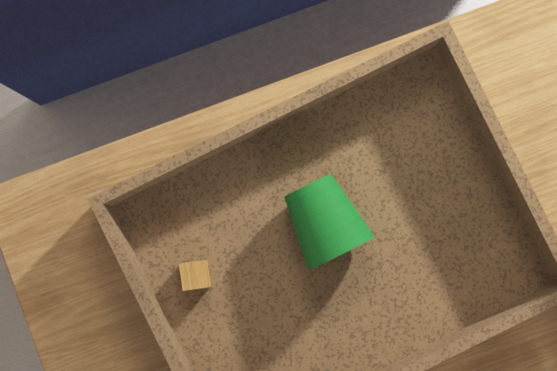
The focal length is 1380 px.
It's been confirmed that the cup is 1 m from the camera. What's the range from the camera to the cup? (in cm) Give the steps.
Distance = 100.0 cm (from the question)
There's nothing to calculate: the depth is 100.0 cm.
